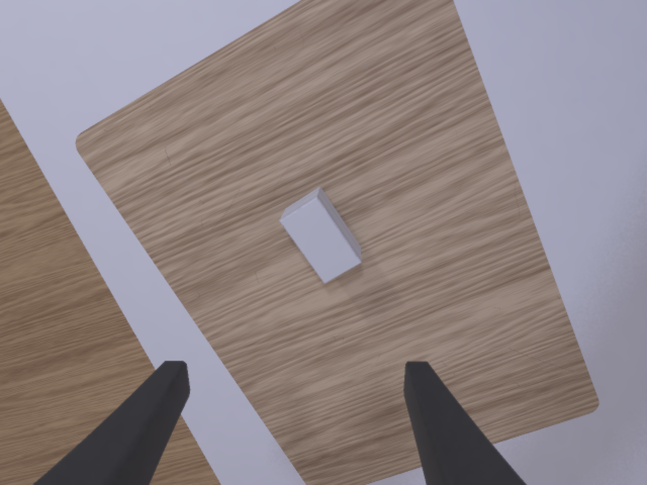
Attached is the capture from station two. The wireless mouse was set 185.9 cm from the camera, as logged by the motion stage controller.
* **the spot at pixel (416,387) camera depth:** 11.6 cm
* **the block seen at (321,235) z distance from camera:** 27.9 cm
